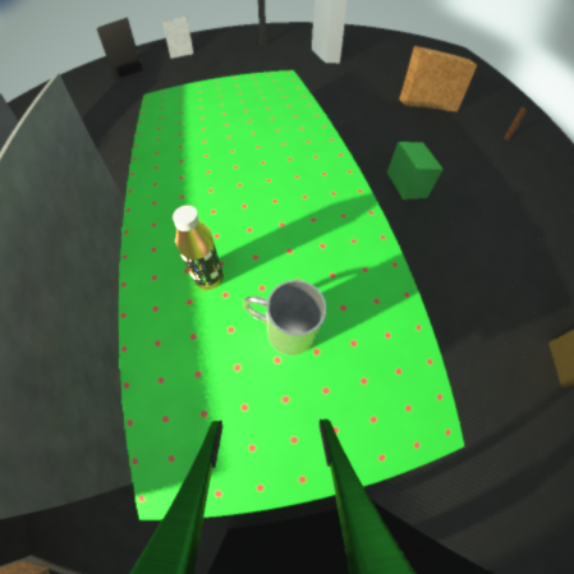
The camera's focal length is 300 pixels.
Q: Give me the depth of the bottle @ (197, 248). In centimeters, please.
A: 37.2 cm from the camera.
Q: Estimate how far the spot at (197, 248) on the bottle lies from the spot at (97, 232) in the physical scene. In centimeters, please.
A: Roughly 74.5 cm.
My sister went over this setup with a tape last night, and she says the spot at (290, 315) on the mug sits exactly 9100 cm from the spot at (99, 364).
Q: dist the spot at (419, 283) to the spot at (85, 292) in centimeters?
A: Approximately 132.3 cm.
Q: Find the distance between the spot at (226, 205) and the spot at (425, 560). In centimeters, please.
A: Just about 81.9 cm.
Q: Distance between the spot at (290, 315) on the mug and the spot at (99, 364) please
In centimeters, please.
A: That 9100 cm doesn't fit this picture. I'd estimate 64 cm.
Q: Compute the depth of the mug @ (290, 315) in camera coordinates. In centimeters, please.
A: Estimated at 45.7 cm.
